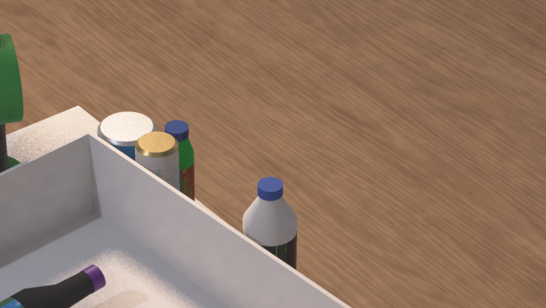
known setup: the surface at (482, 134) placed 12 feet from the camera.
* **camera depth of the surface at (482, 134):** 12 feet
